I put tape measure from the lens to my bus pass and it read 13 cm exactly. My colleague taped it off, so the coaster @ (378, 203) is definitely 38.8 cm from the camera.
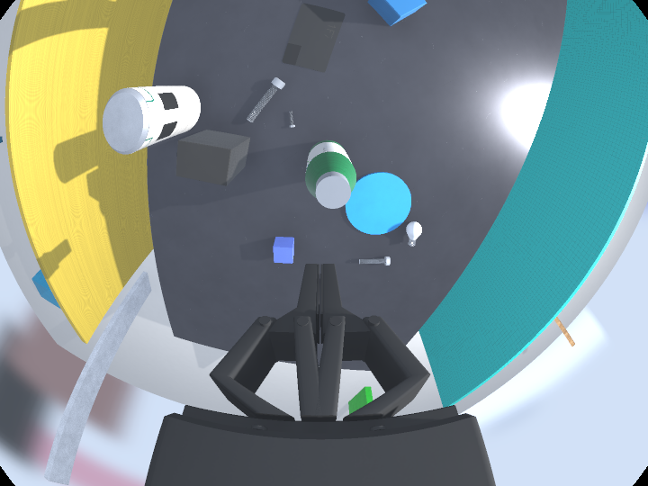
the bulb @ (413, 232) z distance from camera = 39.4 cm
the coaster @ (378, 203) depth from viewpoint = 38.8 cm
